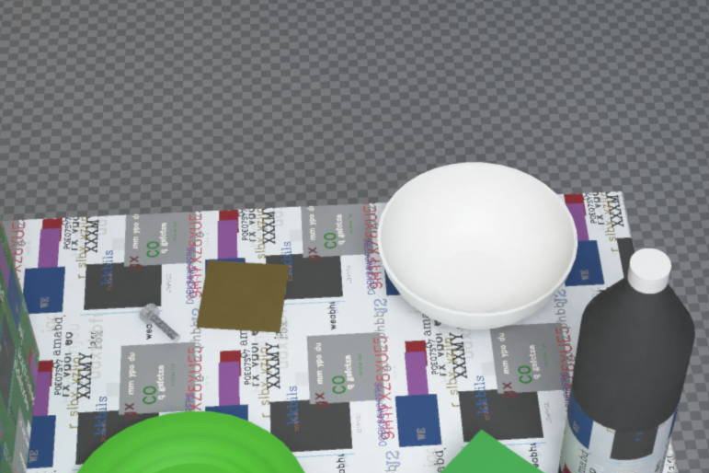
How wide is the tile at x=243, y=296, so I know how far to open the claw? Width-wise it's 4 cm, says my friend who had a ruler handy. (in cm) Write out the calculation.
True size = 4.0 cm, as given
There's nothing to calculate: the width is 4.0 cm.
